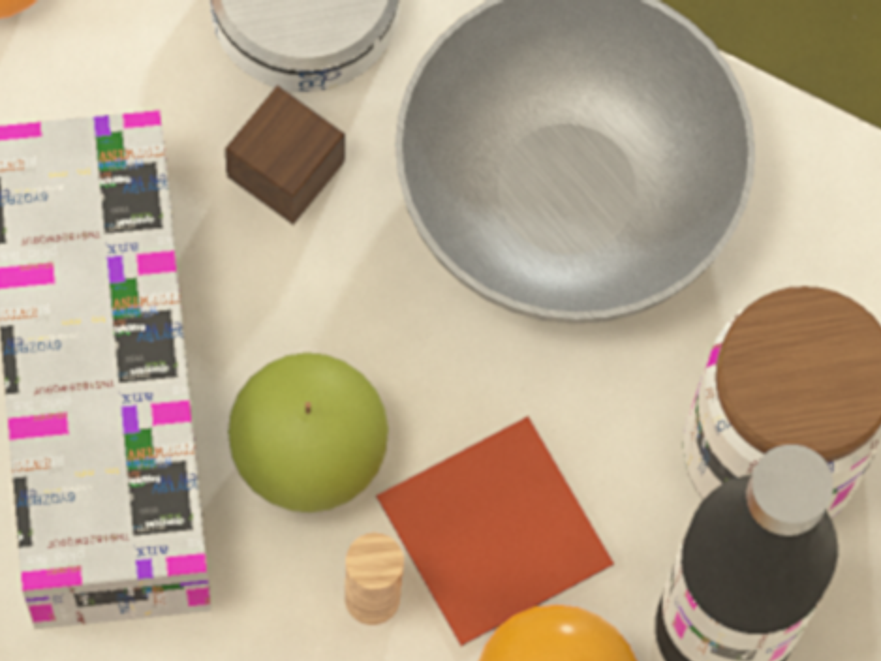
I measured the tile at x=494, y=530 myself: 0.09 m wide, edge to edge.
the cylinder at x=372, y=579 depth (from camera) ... 1.77 m
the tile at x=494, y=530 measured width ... 0.09 m
